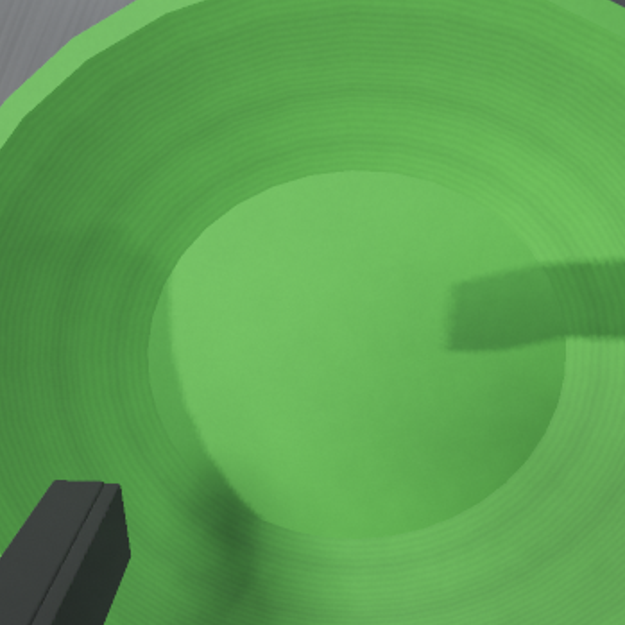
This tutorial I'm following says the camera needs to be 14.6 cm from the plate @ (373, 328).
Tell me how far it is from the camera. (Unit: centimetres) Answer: 11.9 centimetres.
